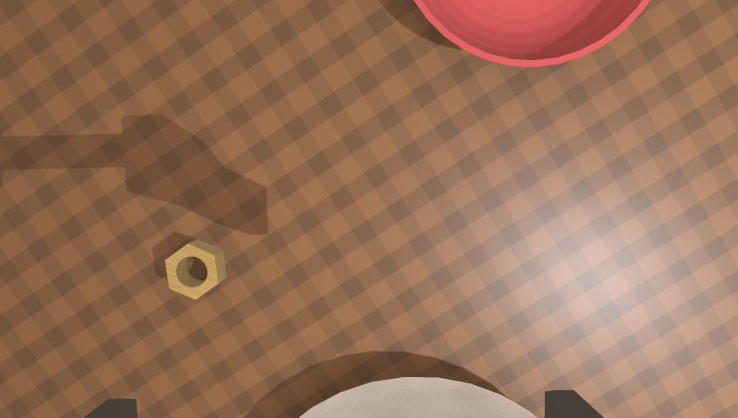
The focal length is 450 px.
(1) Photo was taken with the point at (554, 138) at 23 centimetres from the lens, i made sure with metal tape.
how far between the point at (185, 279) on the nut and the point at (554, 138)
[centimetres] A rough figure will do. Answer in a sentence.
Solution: It comes to 20 centimetres.
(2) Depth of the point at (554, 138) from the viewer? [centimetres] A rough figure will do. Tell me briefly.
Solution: Depth: 23 centimetres.
